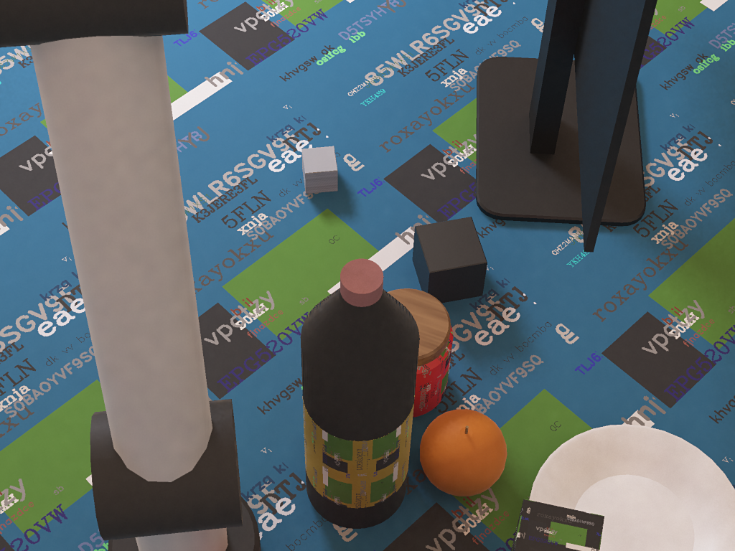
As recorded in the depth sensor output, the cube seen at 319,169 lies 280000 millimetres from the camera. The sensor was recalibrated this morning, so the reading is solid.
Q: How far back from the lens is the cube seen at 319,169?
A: 280000 millimetres can't be right. It looks like about 1378 millimetres.
